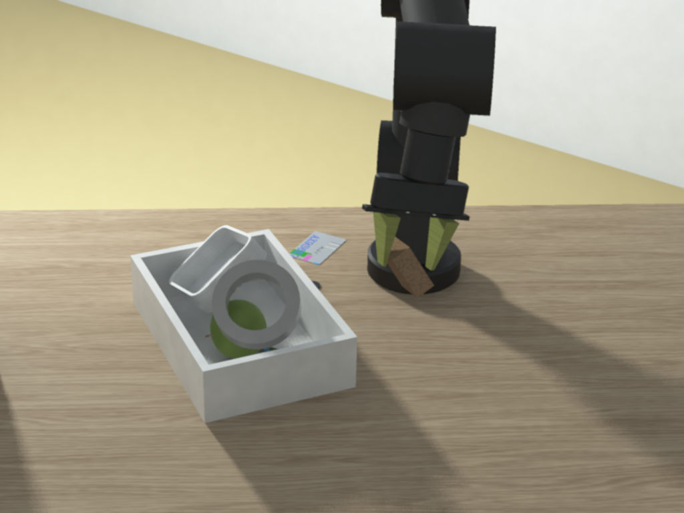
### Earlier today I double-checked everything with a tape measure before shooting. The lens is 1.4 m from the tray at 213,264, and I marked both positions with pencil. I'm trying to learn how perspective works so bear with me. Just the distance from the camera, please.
You said it's 1.4 m.

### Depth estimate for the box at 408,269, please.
1.2 m.

